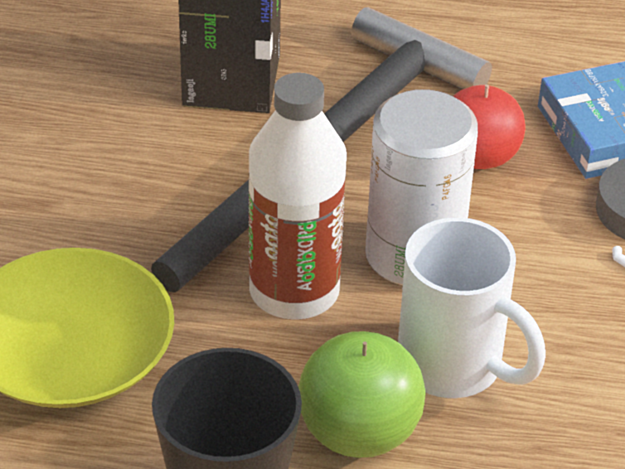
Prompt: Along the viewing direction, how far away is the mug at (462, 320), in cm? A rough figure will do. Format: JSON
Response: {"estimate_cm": 108}

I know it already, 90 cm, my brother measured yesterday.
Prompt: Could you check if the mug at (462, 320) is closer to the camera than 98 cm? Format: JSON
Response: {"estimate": true}

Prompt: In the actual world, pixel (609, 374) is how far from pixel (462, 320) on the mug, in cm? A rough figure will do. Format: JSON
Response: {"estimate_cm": 10}

